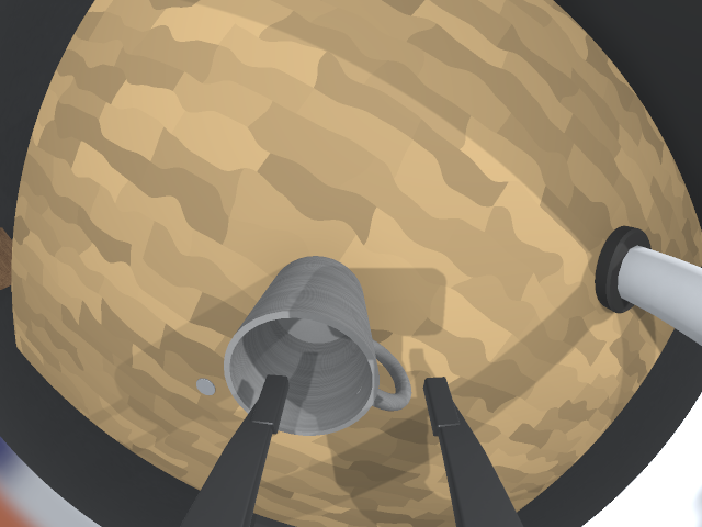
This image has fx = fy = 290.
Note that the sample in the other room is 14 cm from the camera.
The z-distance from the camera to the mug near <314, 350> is 21 cm.
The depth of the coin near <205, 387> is 23 cm.
